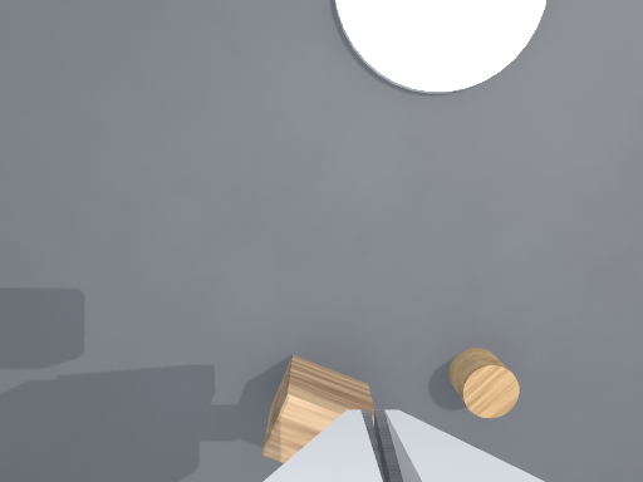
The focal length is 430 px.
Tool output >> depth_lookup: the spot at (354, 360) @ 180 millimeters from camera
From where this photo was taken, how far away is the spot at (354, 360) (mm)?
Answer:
180
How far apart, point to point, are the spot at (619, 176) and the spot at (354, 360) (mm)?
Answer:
131
